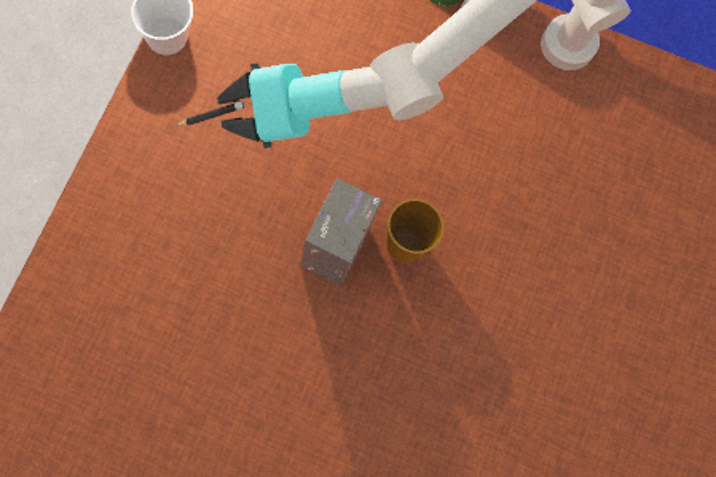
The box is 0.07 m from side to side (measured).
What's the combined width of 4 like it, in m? 0.28 m
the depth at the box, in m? around 1.48 m
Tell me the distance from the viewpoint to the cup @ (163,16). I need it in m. around 1.76 m
